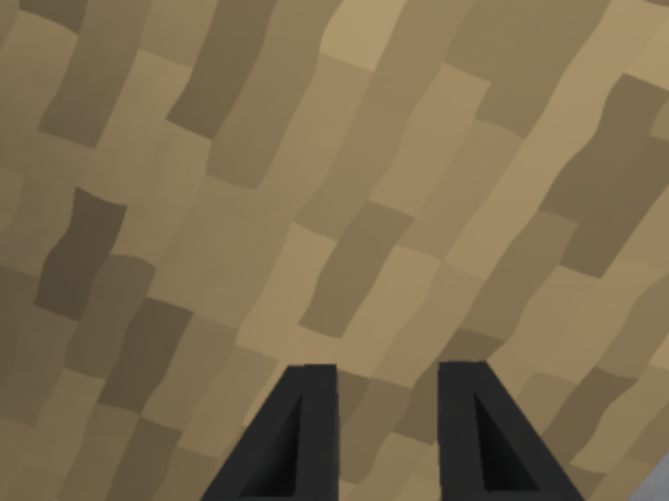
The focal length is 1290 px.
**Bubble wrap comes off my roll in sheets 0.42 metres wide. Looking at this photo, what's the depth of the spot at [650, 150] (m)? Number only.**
0.49

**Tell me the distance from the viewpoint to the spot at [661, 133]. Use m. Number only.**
0.485

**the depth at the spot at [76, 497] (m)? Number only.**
0.628

